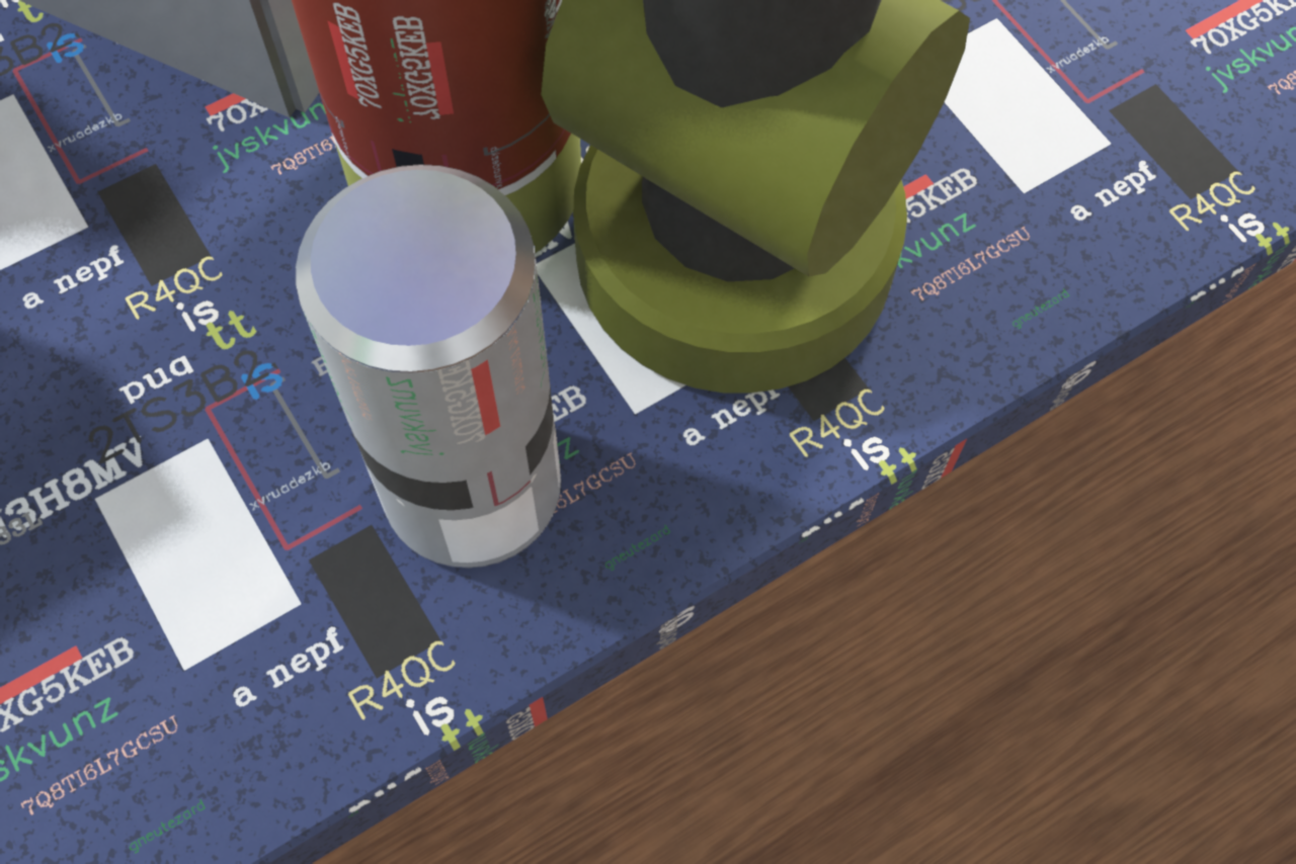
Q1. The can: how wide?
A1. Around 5.1 centimetres.

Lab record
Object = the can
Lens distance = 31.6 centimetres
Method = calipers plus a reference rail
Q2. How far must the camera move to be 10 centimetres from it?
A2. 21.6 centimetres.

